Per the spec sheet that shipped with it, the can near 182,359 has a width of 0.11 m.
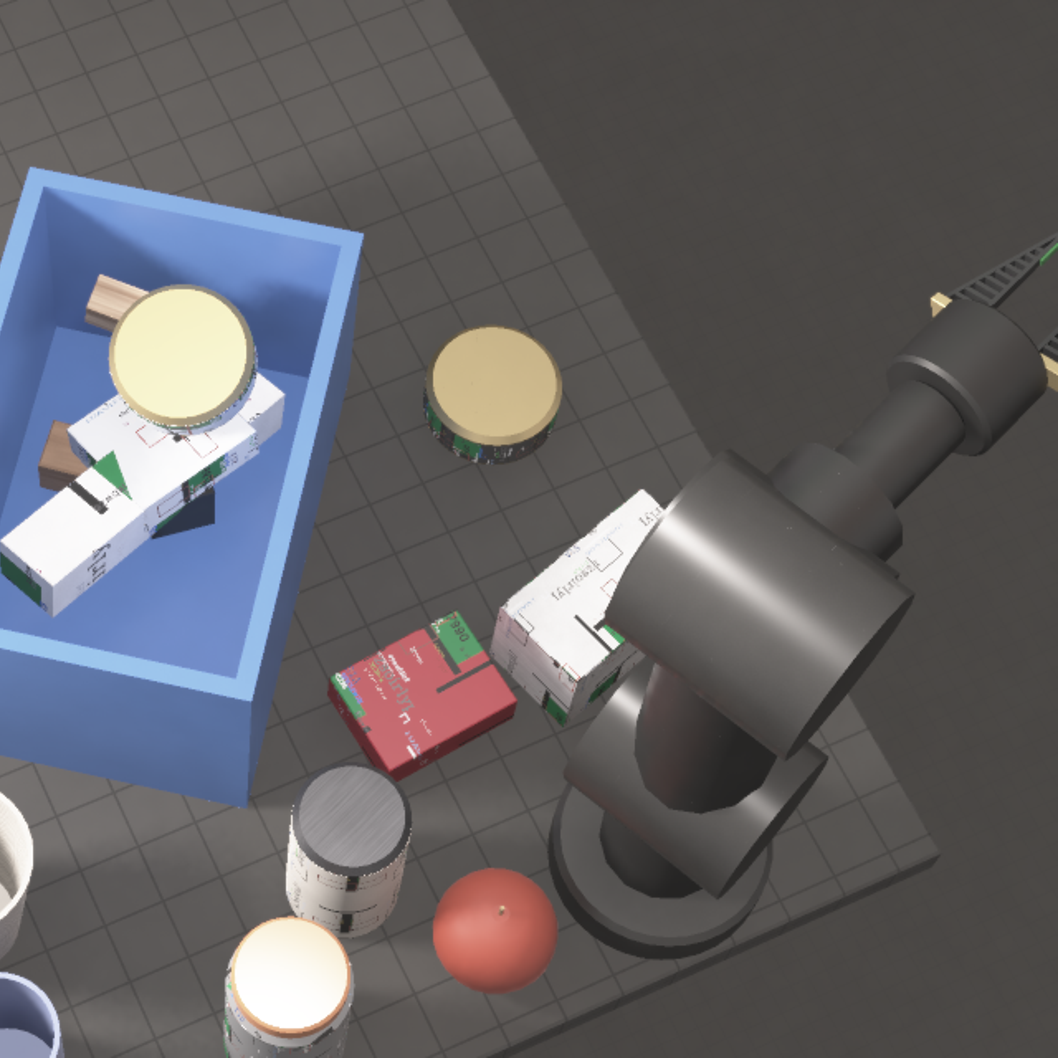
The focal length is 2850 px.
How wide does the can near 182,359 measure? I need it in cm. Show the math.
Actual size: about 11.0 cm, as given
Answer: 11.0 cm
